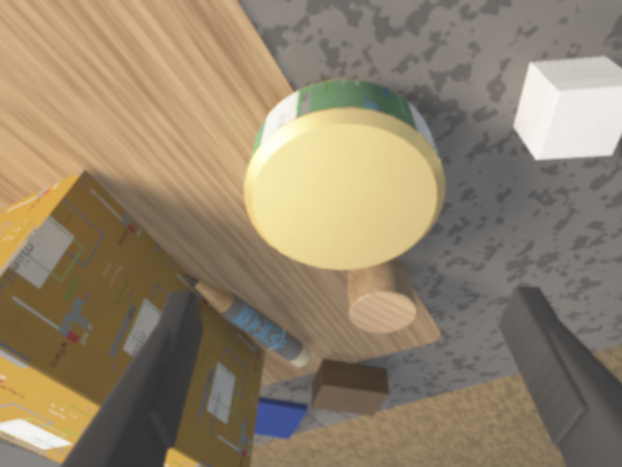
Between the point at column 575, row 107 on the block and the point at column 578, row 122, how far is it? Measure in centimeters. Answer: I get 0.7 centimetres.
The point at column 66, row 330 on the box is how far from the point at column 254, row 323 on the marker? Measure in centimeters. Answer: Somewhere around 11.9 centimetres.
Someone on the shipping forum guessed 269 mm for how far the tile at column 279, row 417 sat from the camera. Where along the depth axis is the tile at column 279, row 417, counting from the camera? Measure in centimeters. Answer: About 38 centimetres from the camera.
